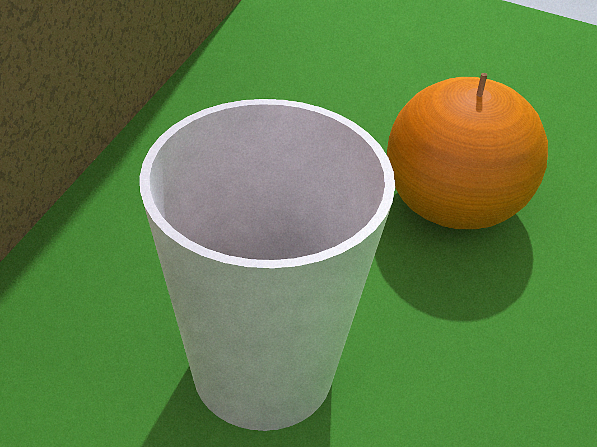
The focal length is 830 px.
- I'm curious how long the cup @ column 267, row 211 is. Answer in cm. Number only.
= 11.1
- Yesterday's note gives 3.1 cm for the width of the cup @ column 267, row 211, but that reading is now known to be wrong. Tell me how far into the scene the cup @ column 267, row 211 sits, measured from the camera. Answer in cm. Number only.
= 30.5
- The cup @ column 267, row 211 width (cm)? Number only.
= 7
